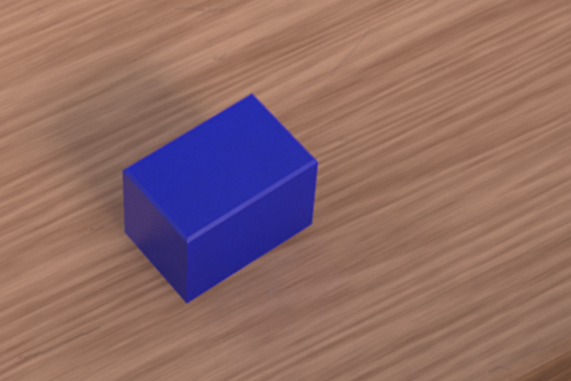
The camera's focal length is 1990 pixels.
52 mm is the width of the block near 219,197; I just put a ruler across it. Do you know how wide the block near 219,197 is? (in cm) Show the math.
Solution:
Real span ≈ 5.2 cm (from the question)
So the width is 5.2 cm.
